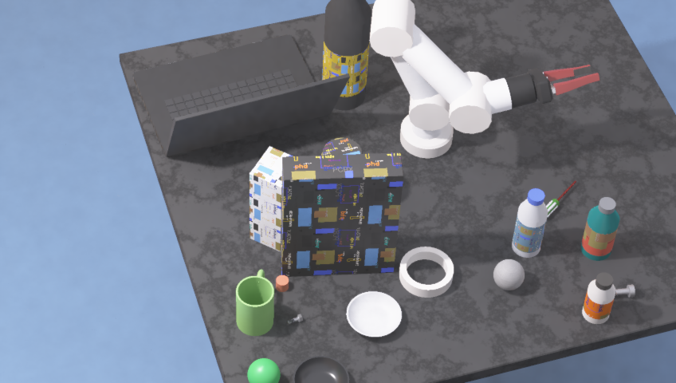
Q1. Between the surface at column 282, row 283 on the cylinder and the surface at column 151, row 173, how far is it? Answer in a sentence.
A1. A string stretched from the surface at column 282, row 283 on the cylinder to the surface at column 151, row 173 would measure 1.1 m.

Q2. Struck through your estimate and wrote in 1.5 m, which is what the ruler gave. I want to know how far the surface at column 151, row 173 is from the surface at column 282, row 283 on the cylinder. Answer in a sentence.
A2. The vector from the surface at column 282, row 283 on the cylinder to the surface at column 151, row 173 has a length of 1.5 m.

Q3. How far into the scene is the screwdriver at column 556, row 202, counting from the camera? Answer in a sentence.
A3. The screwdriver at column 556, row 202 has a depth from the camera of 4.45 m.

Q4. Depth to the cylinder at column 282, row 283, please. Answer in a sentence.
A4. The cylinder at column 282, row 283 is at a depth of 4.24 m.

